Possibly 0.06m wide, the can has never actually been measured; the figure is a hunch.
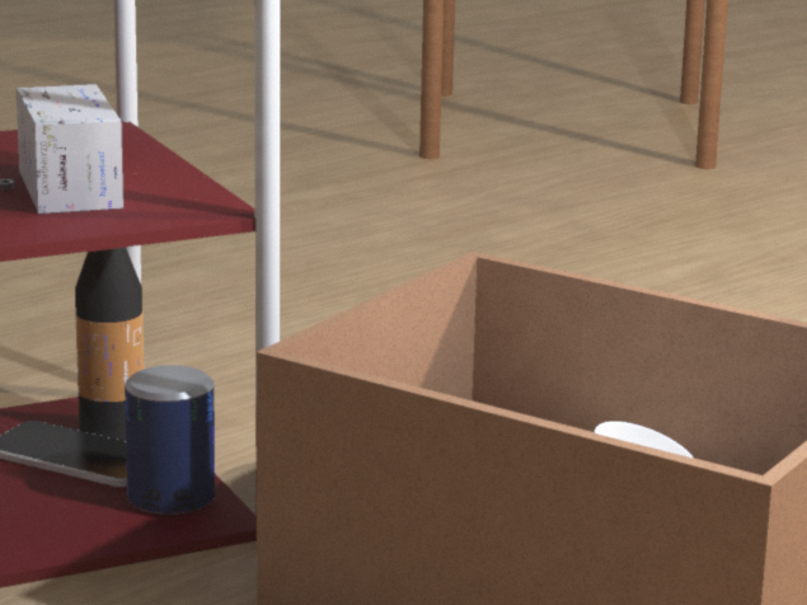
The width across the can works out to 0.07m.
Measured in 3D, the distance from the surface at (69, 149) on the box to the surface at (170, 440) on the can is 0.26m.
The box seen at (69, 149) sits 1.6m from the camera.
